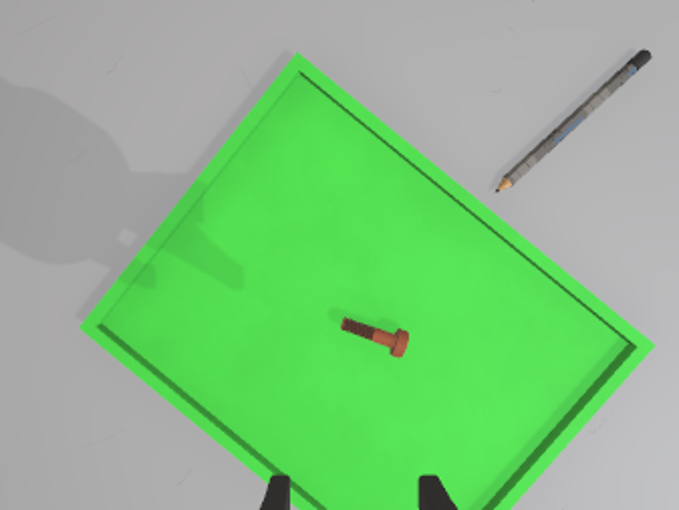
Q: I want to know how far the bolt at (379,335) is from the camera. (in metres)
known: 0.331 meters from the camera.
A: 0.331
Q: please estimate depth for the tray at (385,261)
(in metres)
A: 0.343
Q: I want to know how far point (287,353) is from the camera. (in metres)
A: 0.346
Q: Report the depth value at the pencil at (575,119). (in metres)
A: 0.334
